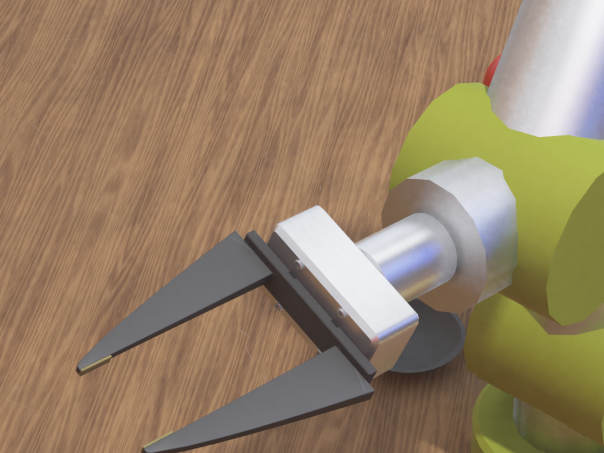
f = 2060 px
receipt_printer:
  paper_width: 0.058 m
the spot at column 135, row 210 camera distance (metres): 1.622
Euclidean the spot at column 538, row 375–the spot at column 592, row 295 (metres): 0.186
